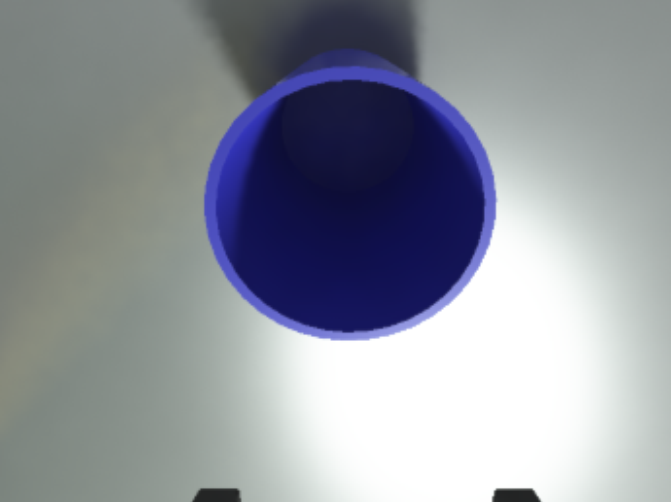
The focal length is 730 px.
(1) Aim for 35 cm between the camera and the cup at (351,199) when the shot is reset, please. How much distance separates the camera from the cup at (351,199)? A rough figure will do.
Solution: 27 cm
